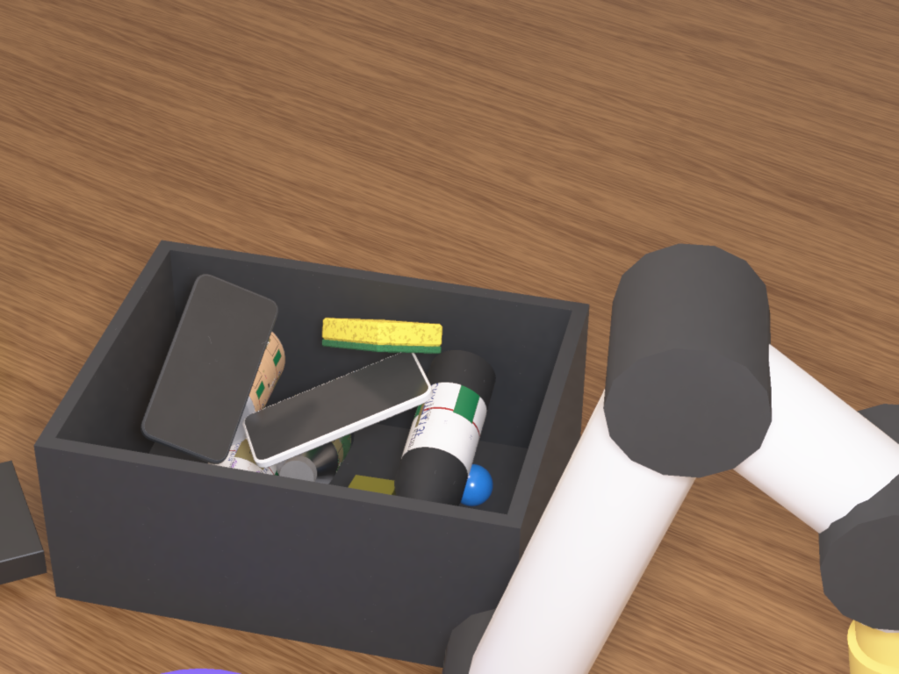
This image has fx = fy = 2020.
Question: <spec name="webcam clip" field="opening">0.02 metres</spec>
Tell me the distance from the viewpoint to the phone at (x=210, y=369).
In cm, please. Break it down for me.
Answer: True size ≈ 7.7 cm
Edges: (167, 353), (252, 384)
Size in pixels = √((252 − 167)² + (384 − 353)²) = 90 px
Depth = focal length × true size ÷ size in pixels = 2020 × 7.7 ÷ 90 = 172.8 cm
